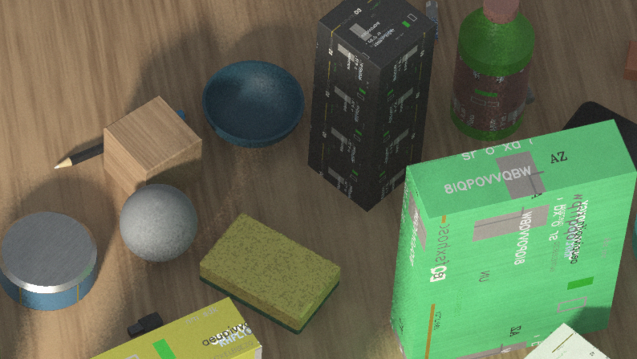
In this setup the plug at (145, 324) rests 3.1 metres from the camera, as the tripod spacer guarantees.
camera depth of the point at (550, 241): 2.99 metres
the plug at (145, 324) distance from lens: 3.1 metres
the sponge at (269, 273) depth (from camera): 3.12 metres
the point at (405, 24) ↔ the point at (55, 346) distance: 0.4 metres
